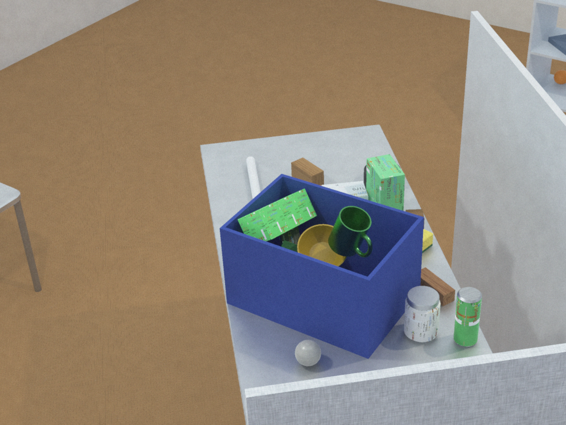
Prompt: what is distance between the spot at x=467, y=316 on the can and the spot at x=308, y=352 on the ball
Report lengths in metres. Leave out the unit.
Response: 0.35

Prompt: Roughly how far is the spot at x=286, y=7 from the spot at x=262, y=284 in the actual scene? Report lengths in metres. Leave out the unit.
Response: 4.15

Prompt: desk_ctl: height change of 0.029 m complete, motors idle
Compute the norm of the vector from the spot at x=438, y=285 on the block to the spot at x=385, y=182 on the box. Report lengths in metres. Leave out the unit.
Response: 0.31

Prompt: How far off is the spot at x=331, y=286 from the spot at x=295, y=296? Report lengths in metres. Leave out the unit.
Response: 0.11

